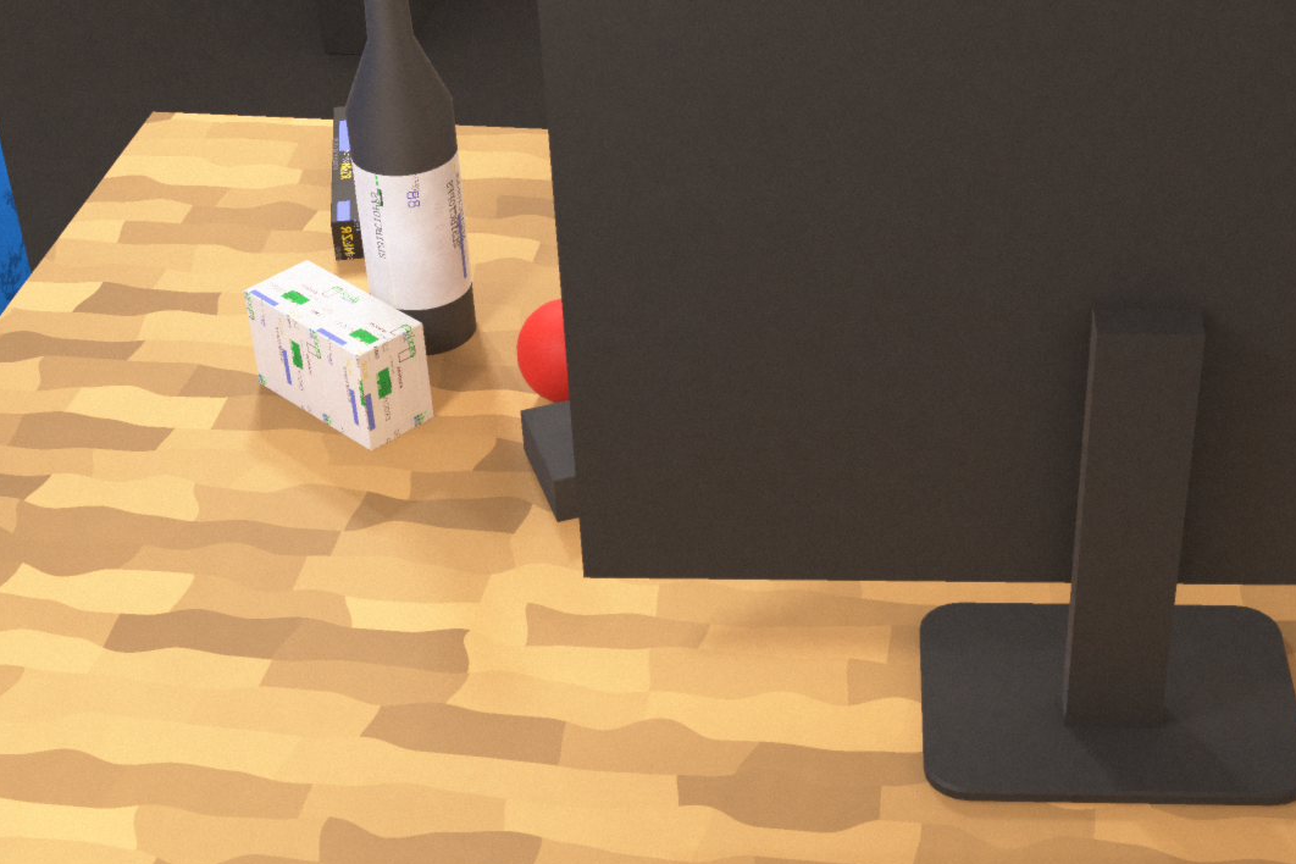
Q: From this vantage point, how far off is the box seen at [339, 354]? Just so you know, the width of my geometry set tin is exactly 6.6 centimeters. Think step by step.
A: True span ≈ 9.7 cm
Edge pixels: (304, 409), (373, 297)
Apparent span = sqrt((373 - 304)^2 + (409 - 297)^2) = 132 px
Focal length ≈ 2300 px
Depth = focal length * true span / apparent span = 2300 * 9.7 / 132 = 169.0 cm
